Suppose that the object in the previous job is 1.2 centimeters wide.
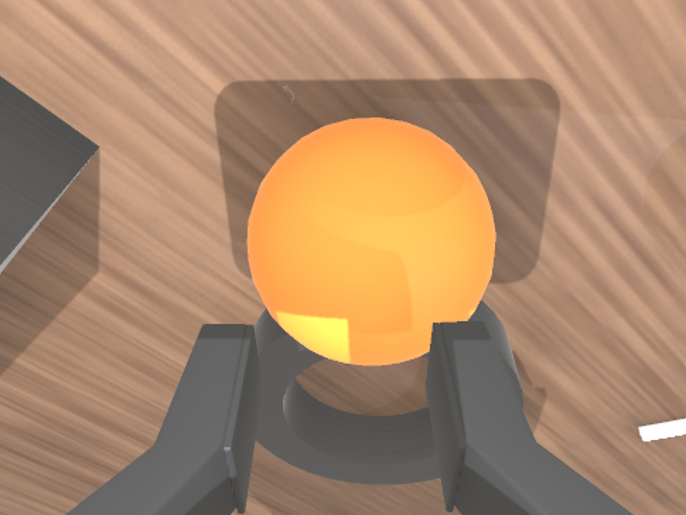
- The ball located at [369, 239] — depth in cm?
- 11.4 centimeters
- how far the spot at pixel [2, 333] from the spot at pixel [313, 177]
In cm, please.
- 18.5 centimeters
